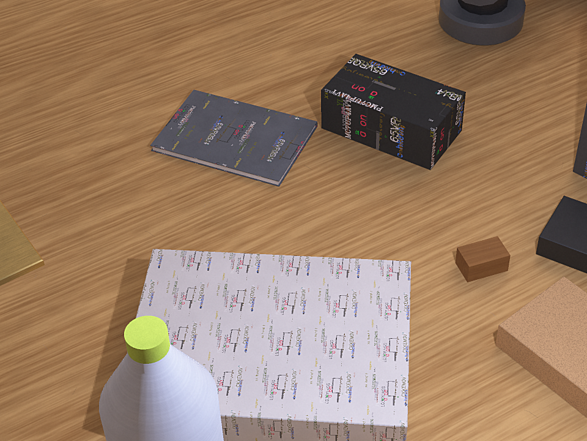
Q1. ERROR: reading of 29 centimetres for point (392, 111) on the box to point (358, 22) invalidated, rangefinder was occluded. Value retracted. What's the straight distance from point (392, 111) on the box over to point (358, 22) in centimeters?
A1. 27.7 centimetres

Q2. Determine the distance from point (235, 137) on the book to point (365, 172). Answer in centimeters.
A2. 16.9 centimetres

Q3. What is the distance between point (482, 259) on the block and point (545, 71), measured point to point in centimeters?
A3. 37.8 centimetres

